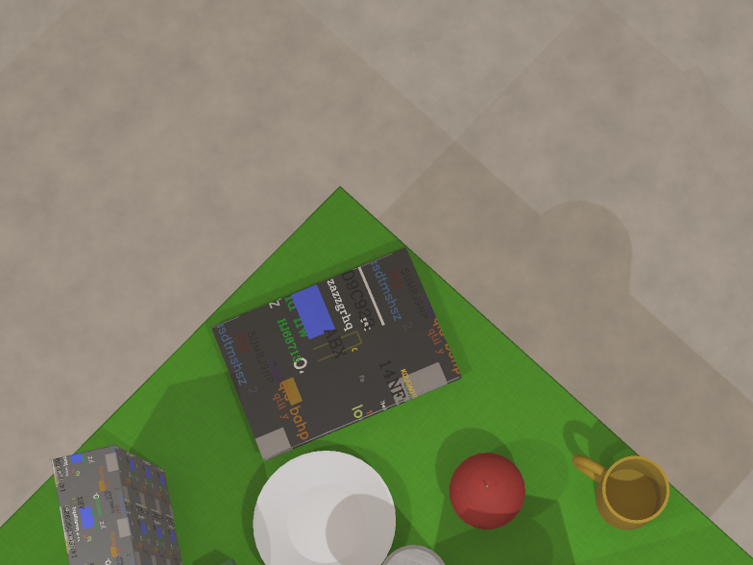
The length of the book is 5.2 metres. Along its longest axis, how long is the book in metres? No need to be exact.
Roughly 0.2 metres. The 5.2 metres figure must have the wrong number or unit.
